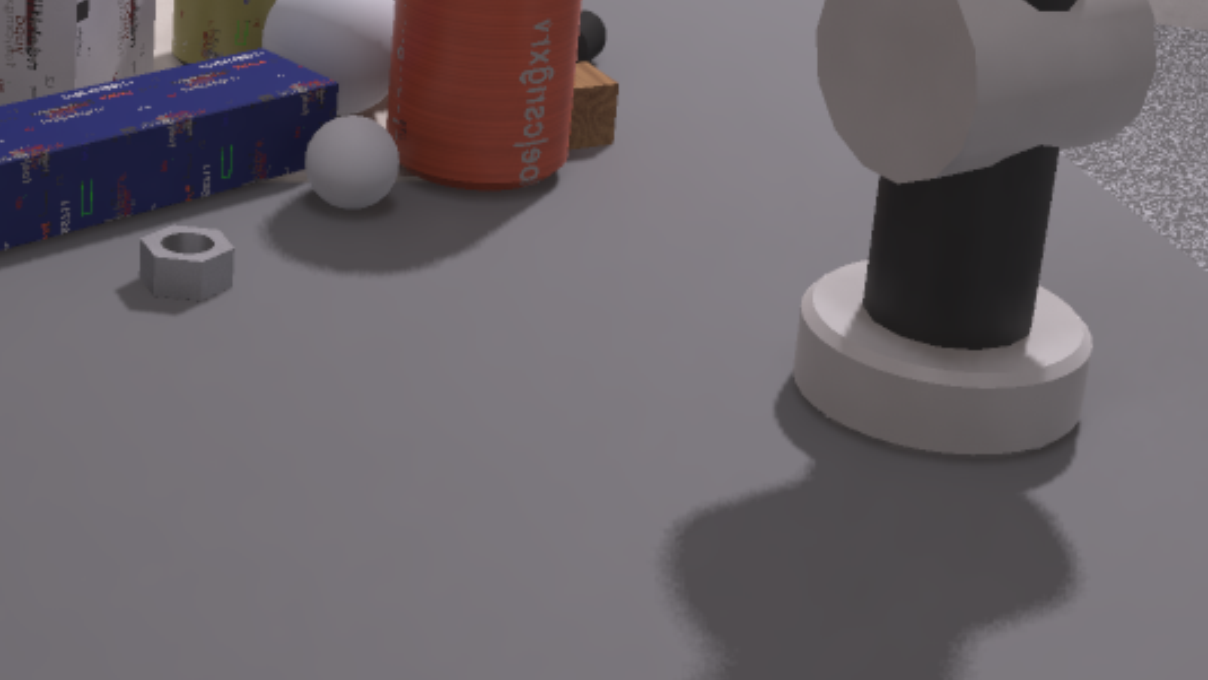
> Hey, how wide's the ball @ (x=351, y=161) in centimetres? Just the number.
3.8
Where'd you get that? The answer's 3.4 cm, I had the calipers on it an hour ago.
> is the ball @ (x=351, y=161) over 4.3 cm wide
no
